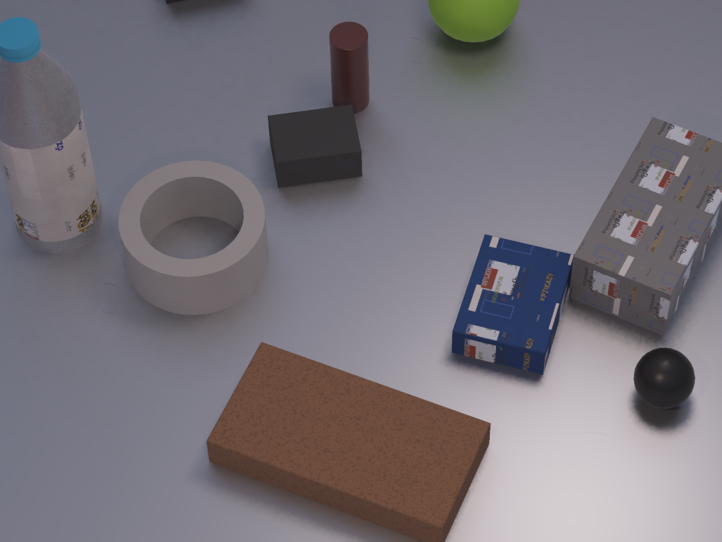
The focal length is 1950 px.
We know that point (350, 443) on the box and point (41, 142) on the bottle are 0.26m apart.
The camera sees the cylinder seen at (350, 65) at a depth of 1.29m.
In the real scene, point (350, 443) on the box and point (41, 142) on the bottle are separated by 0.26m, point to point.
